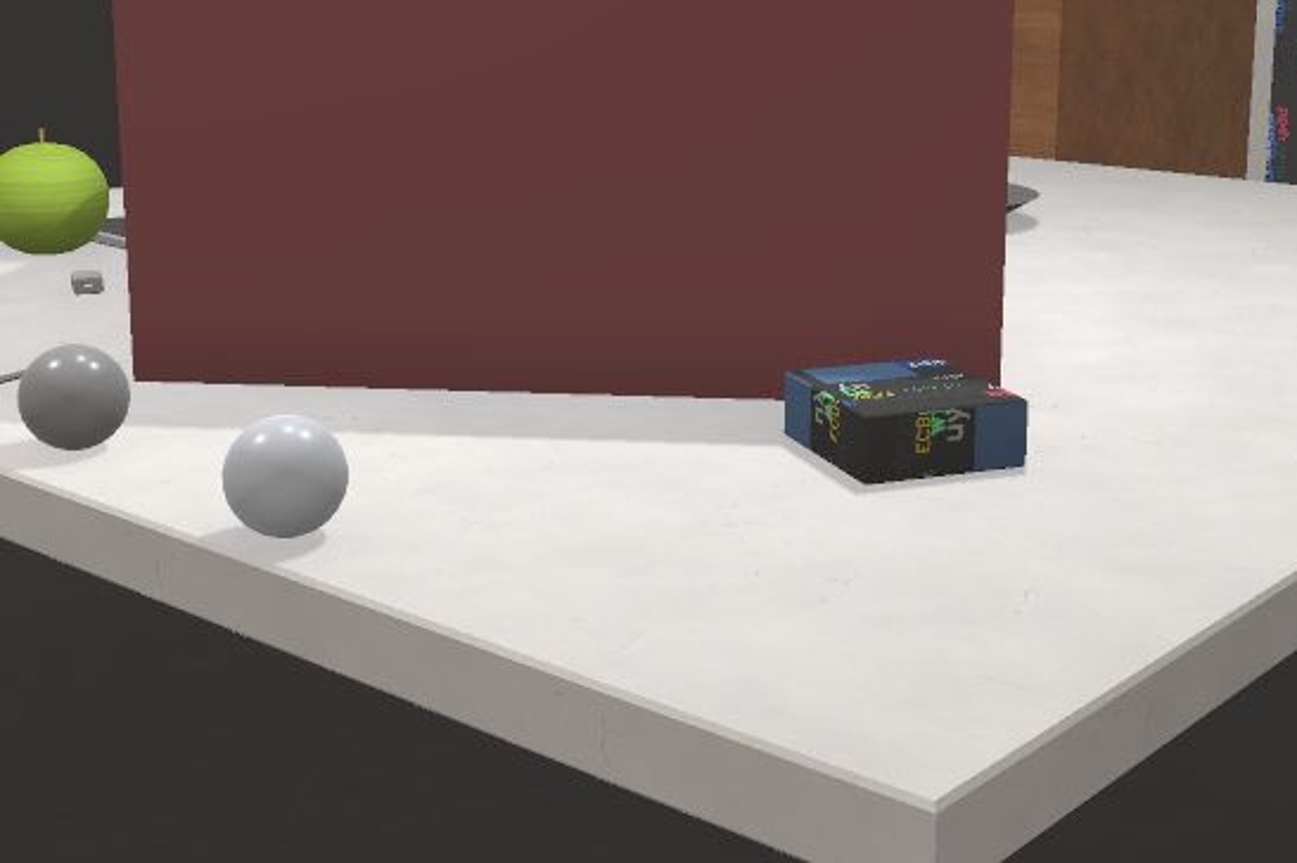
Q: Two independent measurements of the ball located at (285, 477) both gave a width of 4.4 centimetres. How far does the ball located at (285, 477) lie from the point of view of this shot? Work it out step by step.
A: Real span = 4.4 cm (given)
Opposite edges: (224, 476), (347, 476)
Apparent span = 347 - 224 = 123 px
Focal length: about 1870 px
Depth = focal length * real span / apparent span = 1870 * 4.4 / 123 = 66.9 cm
